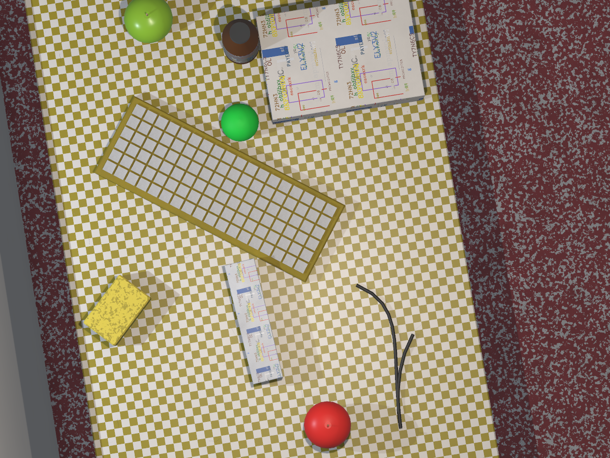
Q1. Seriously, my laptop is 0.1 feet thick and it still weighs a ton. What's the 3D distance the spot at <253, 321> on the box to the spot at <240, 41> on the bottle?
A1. about 1.4 feet

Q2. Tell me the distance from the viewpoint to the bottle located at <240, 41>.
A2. about 11.1 feet

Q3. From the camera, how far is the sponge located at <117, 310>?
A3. about 11.4 feet

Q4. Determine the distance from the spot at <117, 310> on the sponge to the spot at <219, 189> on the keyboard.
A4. about 0.8 feet

